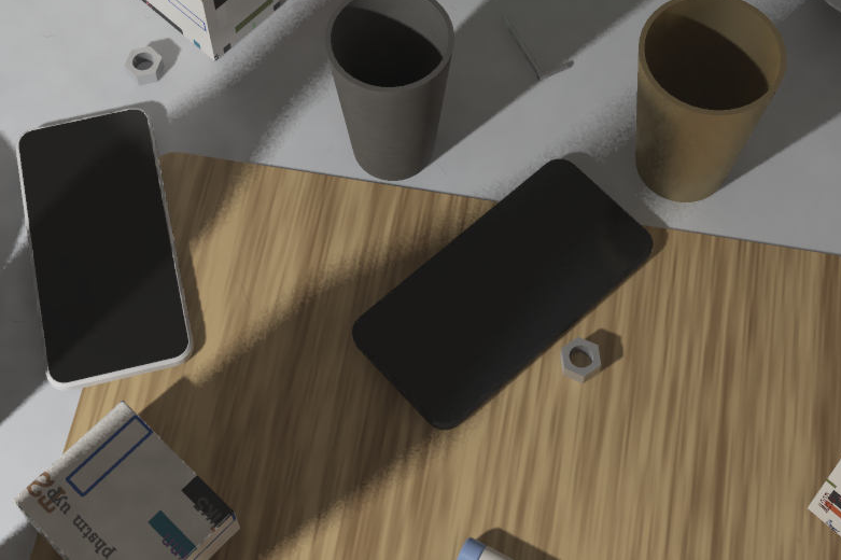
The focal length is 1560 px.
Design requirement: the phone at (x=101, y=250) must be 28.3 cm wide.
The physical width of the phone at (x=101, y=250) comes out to 7.8 cm.
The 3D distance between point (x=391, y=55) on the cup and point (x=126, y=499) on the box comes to 27.3 cm.
